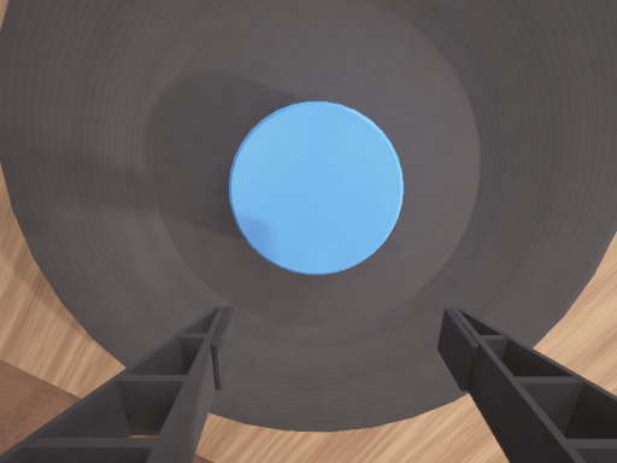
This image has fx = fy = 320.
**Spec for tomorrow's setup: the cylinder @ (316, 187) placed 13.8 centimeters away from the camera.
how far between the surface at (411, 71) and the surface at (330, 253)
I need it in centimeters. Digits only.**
7.7

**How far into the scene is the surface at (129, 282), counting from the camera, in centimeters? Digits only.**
14.2

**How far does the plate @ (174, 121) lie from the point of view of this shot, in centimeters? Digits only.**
12.9

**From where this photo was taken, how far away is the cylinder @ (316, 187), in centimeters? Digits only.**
11.3

